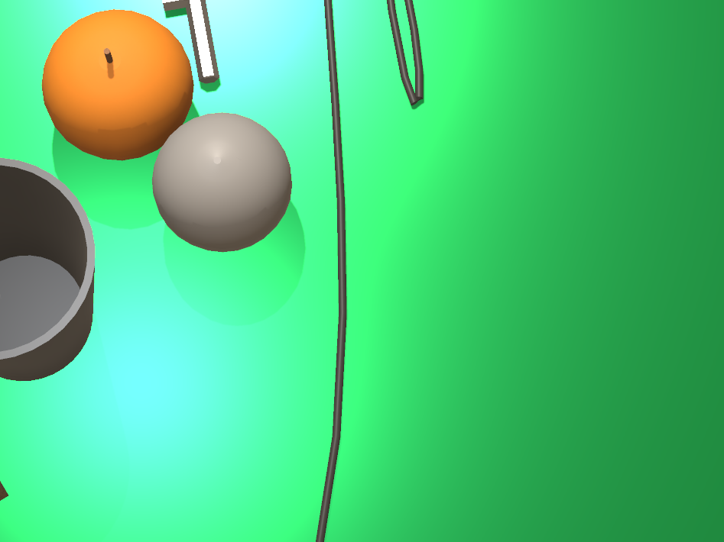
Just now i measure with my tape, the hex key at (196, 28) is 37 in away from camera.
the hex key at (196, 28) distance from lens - 37 in
